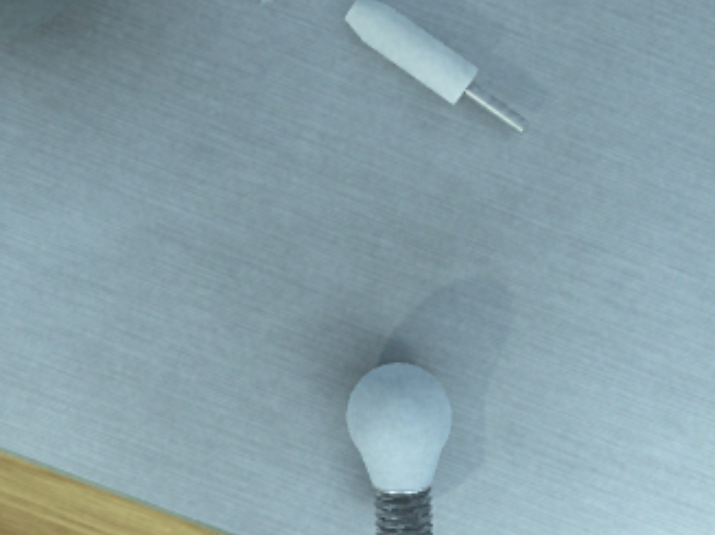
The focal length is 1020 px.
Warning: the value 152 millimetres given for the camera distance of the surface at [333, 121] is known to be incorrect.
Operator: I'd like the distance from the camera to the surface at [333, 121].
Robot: 251 millimetres
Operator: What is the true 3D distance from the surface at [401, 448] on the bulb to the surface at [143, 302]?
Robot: 73 millimetres
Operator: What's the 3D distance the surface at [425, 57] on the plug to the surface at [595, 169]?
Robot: 52 millimetres
